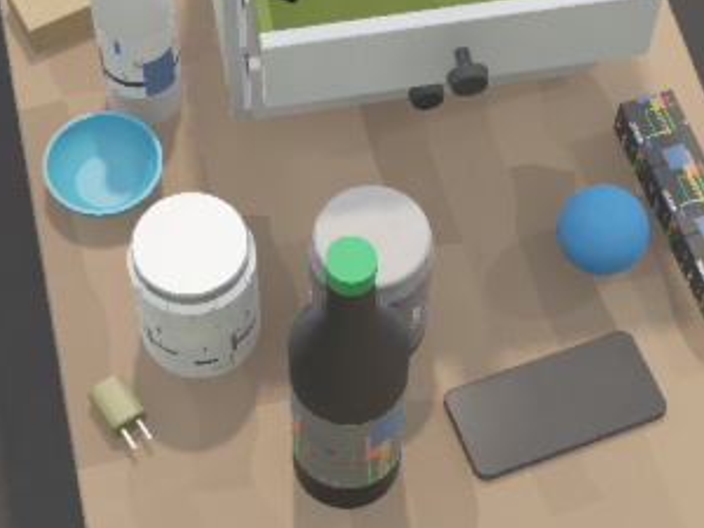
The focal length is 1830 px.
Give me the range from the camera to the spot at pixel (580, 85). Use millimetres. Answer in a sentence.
The spot at pixel (580, 85) is at a depth of 1446 millimetres.

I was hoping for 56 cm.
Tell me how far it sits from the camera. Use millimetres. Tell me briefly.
The spot at pixel (580, 85) sits 1446 millimetres from the camera.

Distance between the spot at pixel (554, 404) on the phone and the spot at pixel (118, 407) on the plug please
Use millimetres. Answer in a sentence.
The Euclidean distance from the spot at pixel (554, 404) on the phone to the spot at pixel (118, 407) on the plug measures 309 millimetres.

